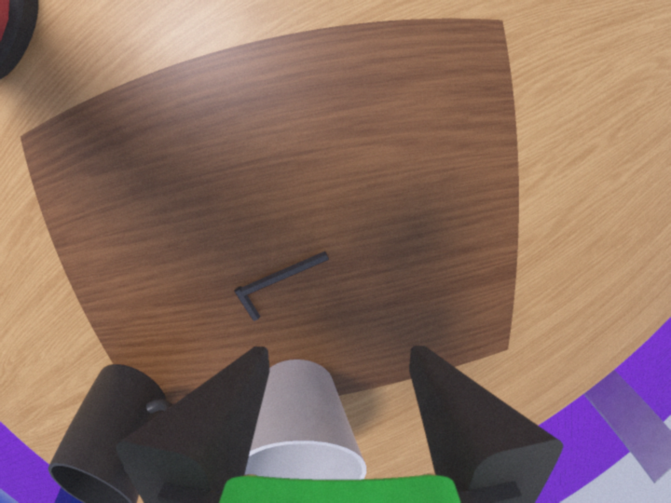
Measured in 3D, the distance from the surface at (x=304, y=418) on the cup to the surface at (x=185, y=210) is 15.6 centimeters.
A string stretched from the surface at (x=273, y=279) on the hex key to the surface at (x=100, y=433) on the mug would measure 18 centimeters.
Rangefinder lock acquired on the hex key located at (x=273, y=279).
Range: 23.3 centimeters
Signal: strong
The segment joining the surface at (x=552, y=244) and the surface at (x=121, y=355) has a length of 38.9 centimeters.
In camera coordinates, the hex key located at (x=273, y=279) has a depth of 23.3 centimeters.
